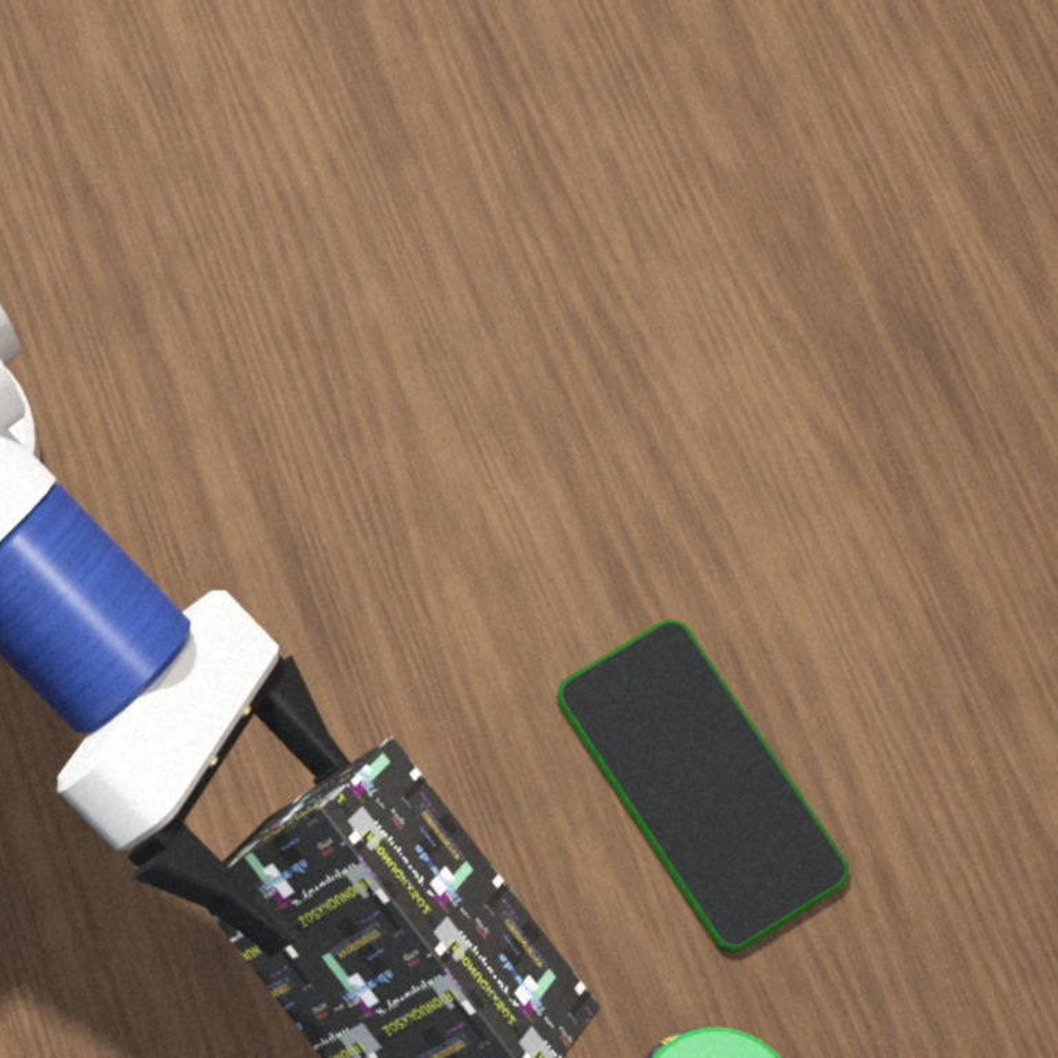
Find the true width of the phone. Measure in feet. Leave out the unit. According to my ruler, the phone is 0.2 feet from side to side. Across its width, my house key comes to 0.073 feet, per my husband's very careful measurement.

0.2

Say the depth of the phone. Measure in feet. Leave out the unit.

3.7

